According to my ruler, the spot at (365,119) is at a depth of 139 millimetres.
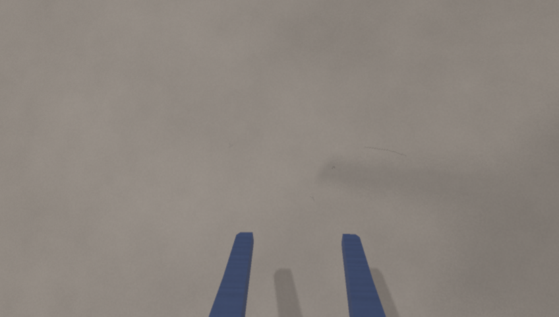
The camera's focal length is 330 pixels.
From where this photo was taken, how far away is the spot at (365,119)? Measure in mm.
According to the information above, 139 millimetres.
